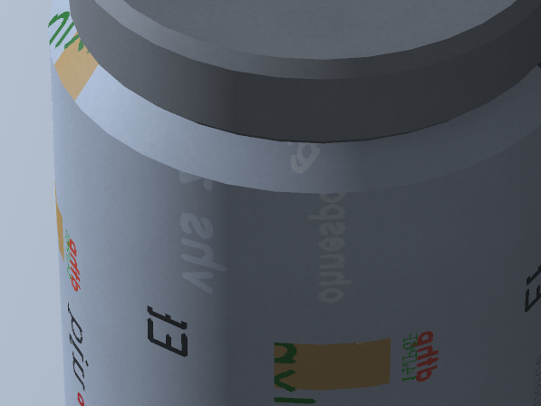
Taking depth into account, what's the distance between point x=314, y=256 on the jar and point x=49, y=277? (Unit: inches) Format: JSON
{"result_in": 6.9}

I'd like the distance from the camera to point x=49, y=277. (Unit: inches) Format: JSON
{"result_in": 28.5}

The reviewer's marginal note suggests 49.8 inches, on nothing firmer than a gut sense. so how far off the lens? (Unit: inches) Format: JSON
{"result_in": 28.5}

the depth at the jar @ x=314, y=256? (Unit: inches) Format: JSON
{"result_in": 21.9}

